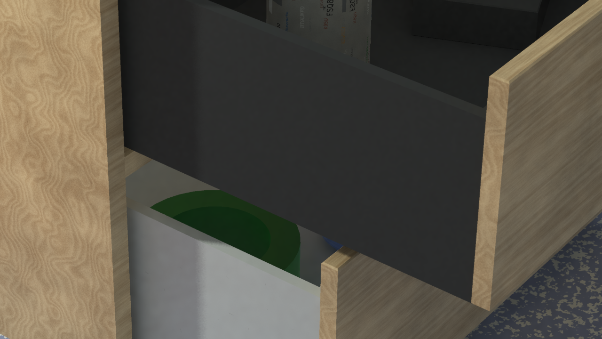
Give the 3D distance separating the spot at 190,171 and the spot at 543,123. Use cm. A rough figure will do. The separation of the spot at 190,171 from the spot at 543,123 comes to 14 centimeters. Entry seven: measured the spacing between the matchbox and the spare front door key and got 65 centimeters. 14
